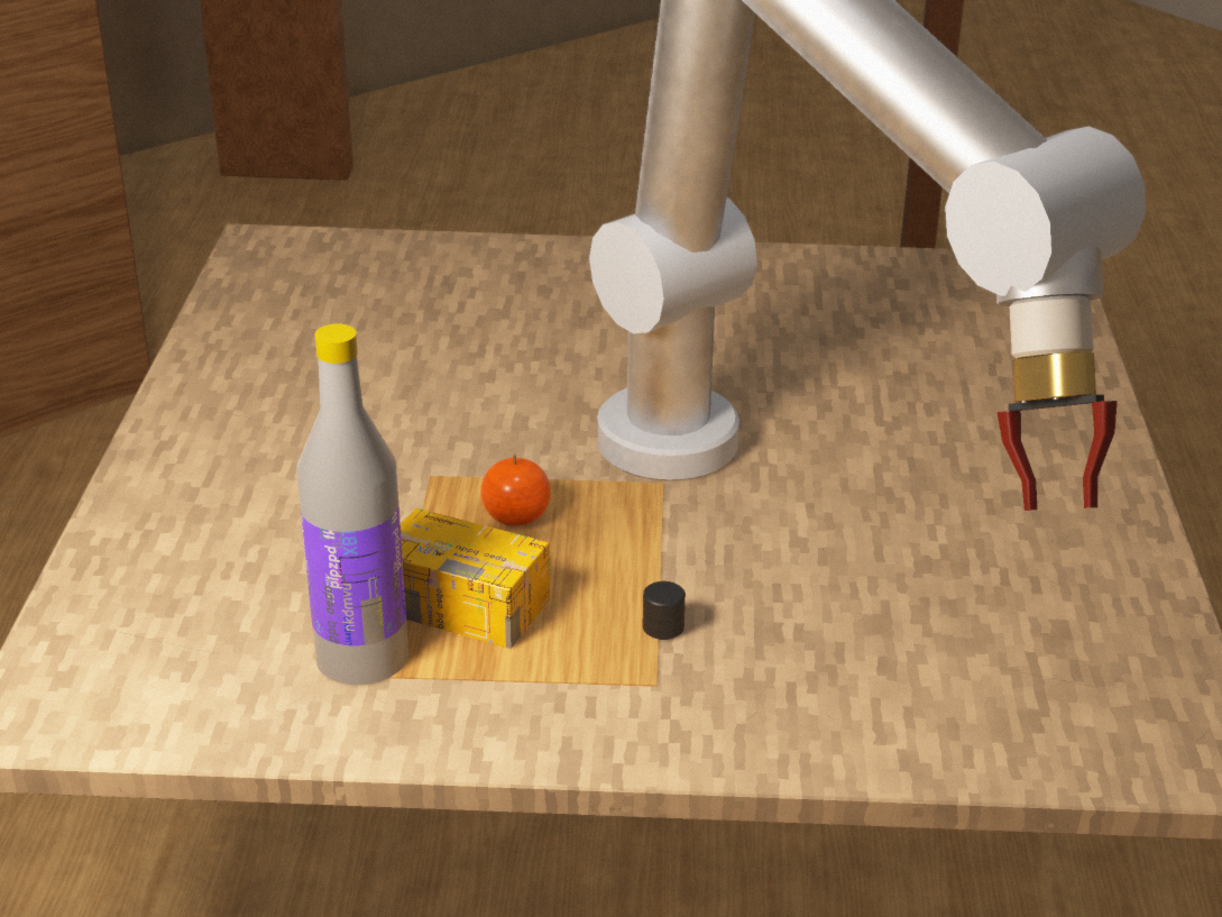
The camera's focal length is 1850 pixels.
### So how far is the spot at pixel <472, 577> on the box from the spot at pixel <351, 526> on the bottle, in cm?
approx. 14 cm

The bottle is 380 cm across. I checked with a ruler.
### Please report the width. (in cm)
380 cm can't be right. It looks like about 7 cm.

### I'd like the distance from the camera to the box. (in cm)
approx. 152 cm

